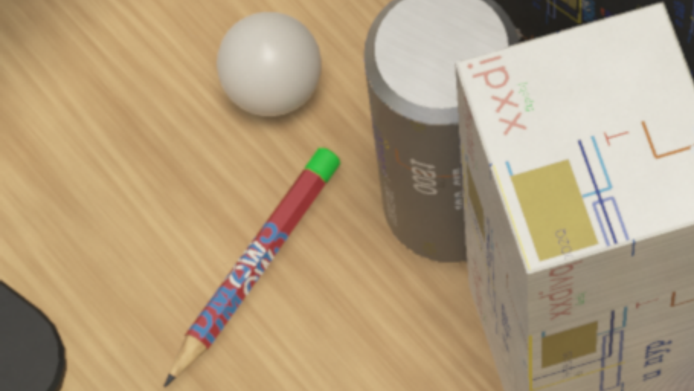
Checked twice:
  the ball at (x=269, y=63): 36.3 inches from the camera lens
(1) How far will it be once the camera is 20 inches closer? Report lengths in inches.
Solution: 16.3
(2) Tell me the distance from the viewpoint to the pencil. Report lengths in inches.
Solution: 36.3
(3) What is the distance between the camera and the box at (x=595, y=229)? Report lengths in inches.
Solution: 29.7
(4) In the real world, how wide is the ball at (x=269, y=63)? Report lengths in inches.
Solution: 1.3
